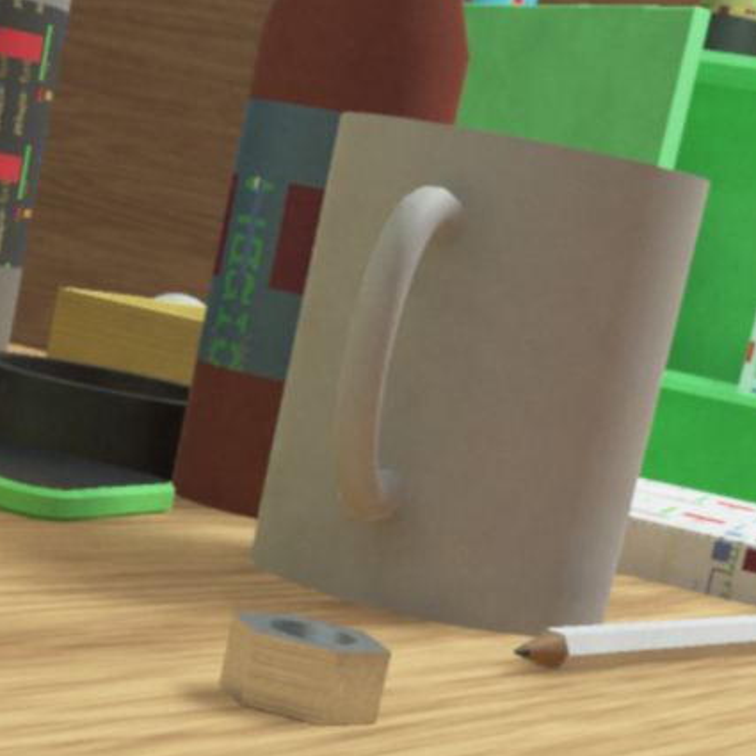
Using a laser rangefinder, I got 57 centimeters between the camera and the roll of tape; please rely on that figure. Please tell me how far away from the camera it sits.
57 centimeters.
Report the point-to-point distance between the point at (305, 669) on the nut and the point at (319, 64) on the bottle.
Roughly 23.7 centimeters.
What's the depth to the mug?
Roughly 43.1 centimeters.
